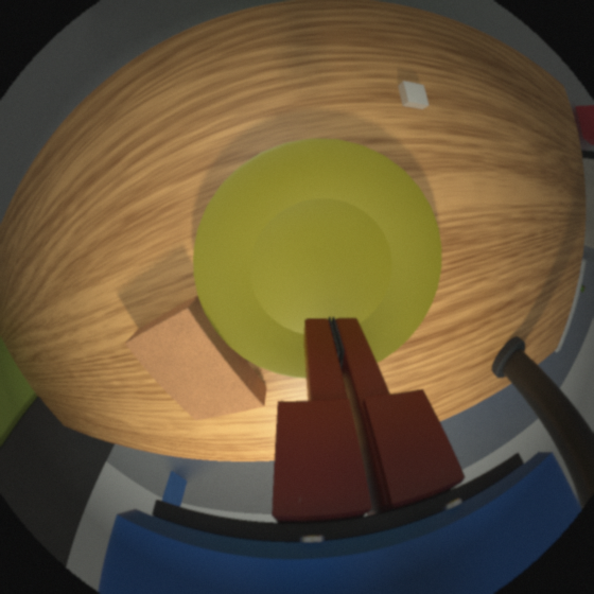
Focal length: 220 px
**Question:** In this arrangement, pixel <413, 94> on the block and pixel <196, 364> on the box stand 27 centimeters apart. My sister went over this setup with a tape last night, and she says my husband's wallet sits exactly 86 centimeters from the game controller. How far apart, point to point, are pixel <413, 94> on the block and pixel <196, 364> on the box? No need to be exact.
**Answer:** You said it's 27 centimeters.

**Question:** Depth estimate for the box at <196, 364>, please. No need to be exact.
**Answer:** It's 16 centimeters away.

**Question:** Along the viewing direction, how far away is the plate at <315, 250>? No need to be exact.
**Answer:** 15 centimeters.

